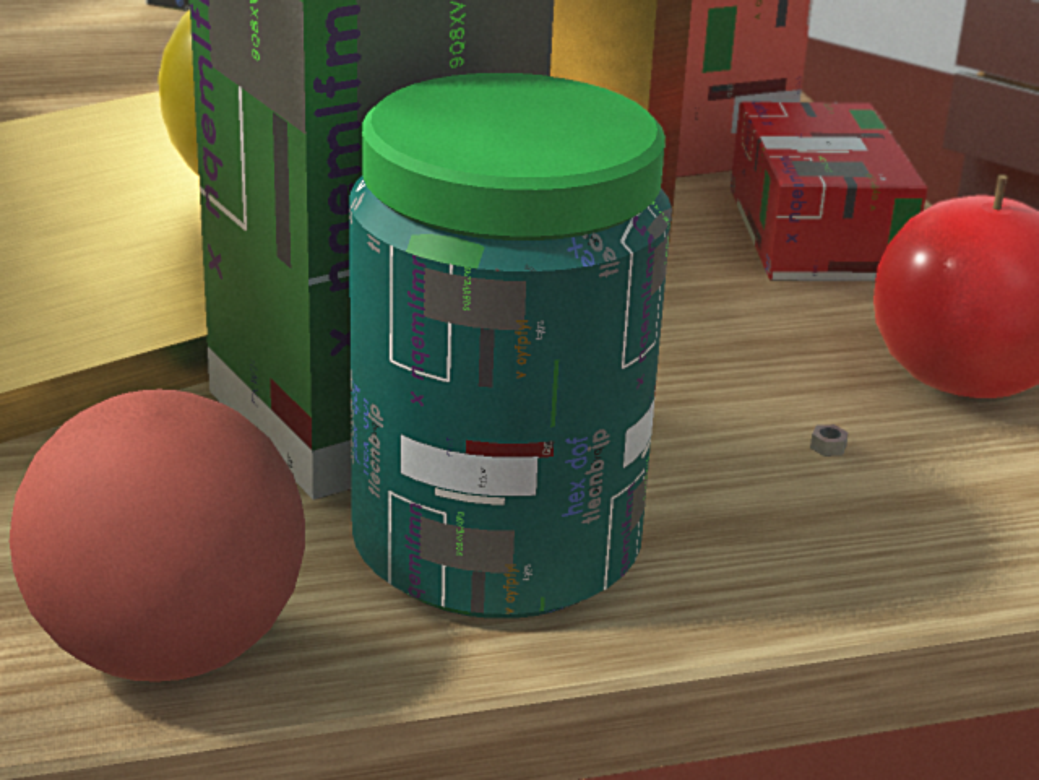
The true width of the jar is 7.3cm.
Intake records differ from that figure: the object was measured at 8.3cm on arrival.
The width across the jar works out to 8.3cm.
